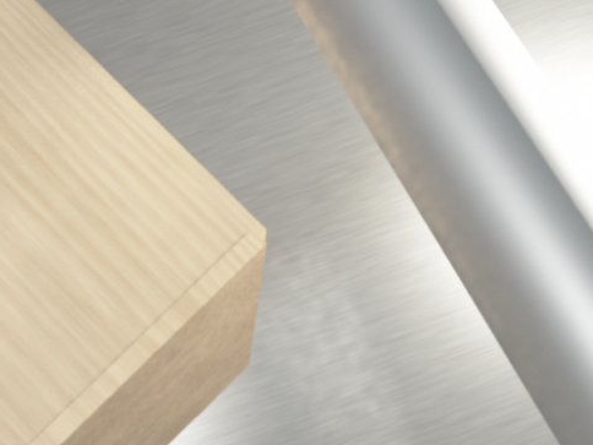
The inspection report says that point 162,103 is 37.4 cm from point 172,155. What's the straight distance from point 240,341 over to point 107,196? 21.3 cm
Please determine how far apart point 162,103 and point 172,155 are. 37.4 cm
